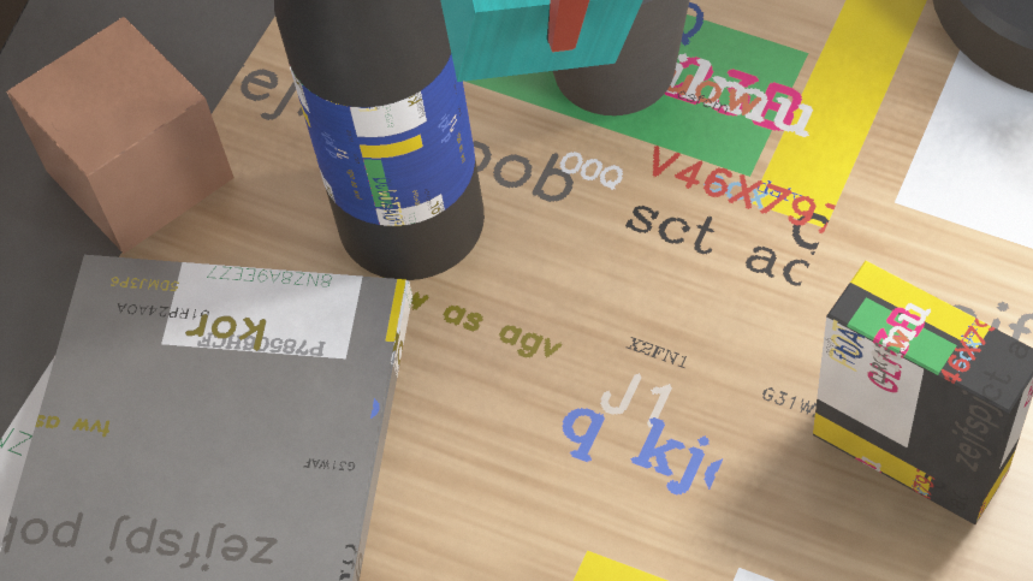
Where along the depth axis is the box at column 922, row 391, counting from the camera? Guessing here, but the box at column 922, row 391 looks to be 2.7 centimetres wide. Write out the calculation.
Real size ≈ 7.7 cm
Edges: (823, 342), (1016, 443)
Apparent size = √((1016 − 823)² + (443 − 342)²) = 218 px
Focal length ≈ 1950 px
Distance from the camera = focal length × real size / apparent size = 1950 × 7.7 / 218 = 68.9 cm
